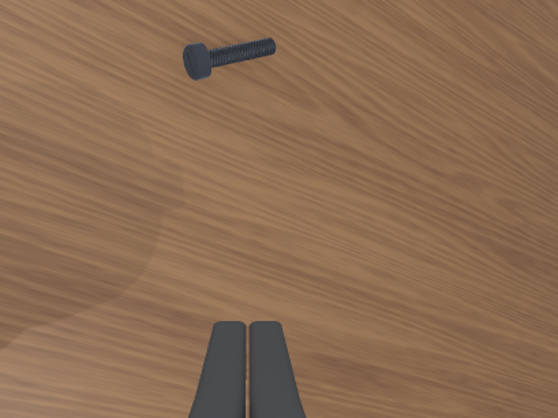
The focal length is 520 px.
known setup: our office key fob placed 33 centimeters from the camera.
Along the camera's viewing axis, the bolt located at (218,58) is 22 centimeters out.
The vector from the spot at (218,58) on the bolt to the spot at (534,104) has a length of 22.8 centimeters.
